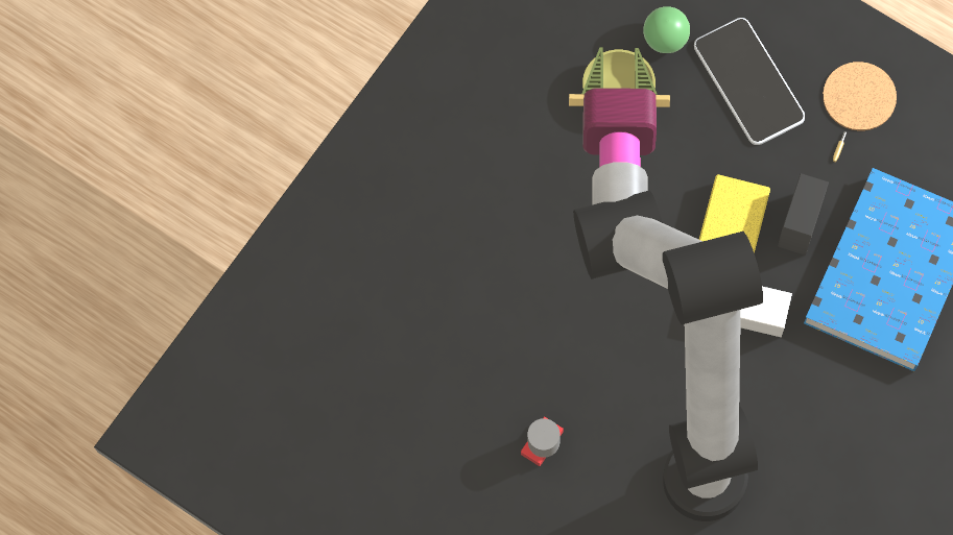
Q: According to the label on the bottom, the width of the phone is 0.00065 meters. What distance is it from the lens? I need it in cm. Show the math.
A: 0.00065 meters can't be right, so I'll go by the picture.
Real span ≈ 7.4 cm
Endpoints: (724, 96), (775, 65)
Apparent span = √((775 − 724)² + (96 − 65)²) = 60 px
Focal length ≈ 2410 px
Depth = focal length × real span ÷ apparent span = 2410 × 7.4 ÷ 60 = 297.2 cm
